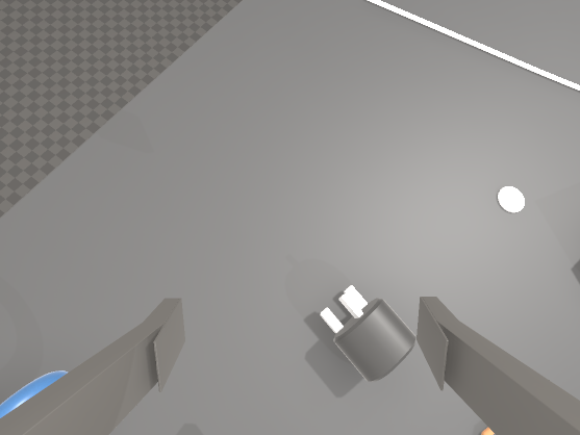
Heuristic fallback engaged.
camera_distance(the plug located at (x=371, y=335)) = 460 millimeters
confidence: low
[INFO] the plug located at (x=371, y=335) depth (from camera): 232 millimeters.
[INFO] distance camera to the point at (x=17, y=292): 248 millimeters.
